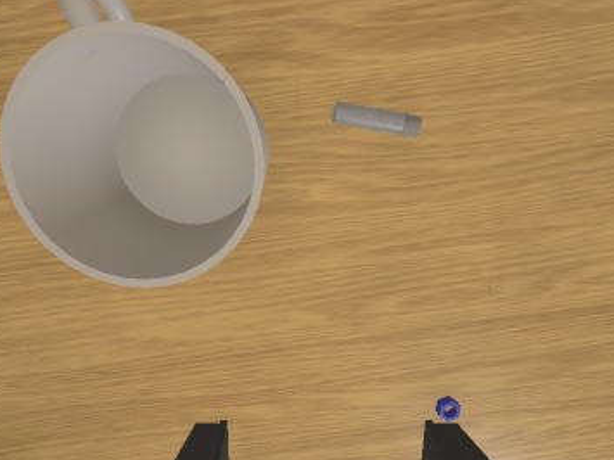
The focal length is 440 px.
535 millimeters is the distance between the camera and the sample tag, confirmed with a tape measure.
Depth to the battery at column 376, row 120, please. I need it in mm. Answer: approximately 225 millimeters
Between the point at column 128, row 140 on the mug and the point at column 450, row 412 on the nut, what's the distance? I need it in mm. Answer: approximately 247 millimeters
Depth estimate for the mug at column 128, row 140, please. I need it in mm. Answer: approximately 224 millimeters
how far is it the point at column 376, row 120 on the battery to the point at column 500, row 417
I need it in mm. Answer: approximately 205 millimeters
